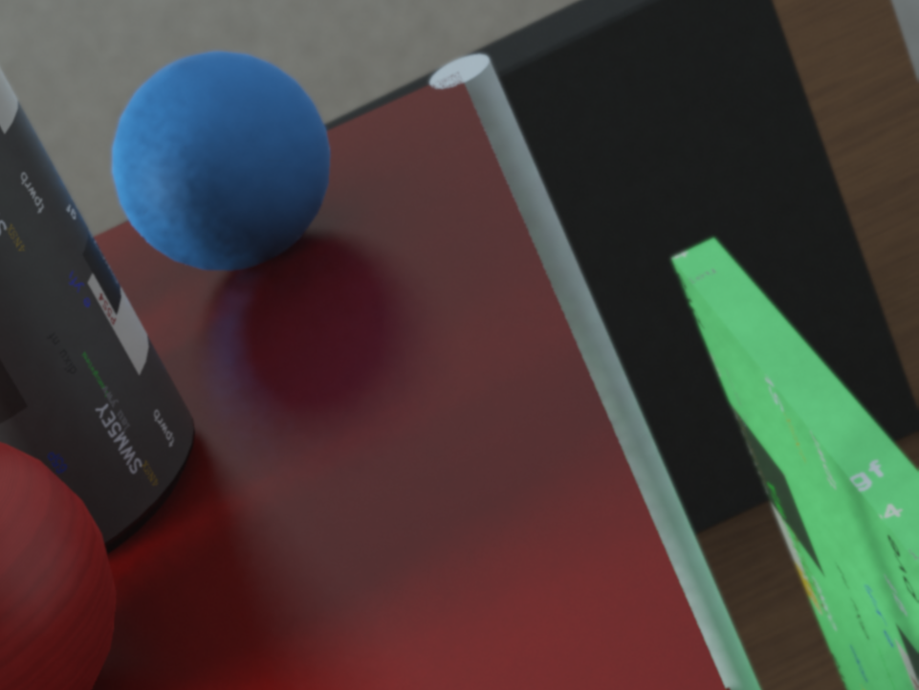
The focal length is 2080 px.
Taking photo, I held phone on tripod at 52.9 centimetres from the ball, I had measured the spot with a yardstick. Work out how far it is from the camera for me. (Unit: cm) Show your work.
Depth = 52.9 cm (given)
There's nothing to calculate: the depth is 52.9 cm.
